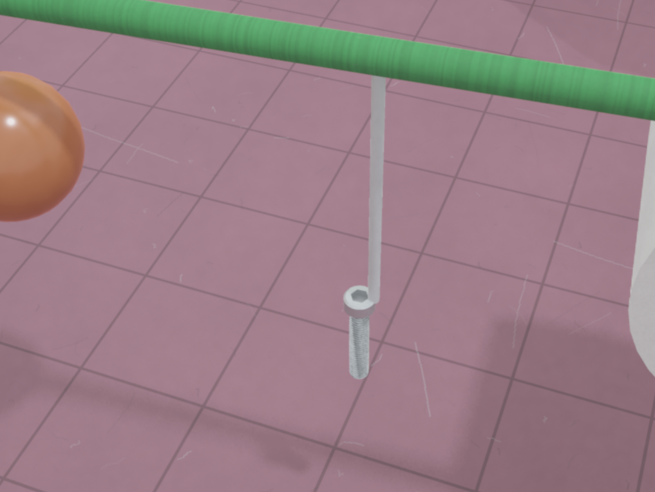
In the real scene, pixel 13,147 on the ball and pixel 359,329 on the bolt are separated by 10.9 cm, point to point.
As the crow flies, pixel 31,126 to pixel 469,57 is 12.3 cm.
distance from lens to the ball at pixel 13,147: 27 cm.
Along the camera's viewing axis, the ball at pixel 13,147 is 27 cm out.
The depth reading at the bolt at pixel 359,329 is 29.4 cm.
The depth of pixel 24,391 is 39.6 cm.
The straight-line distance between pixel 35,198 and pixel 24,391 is 14.1 cm.
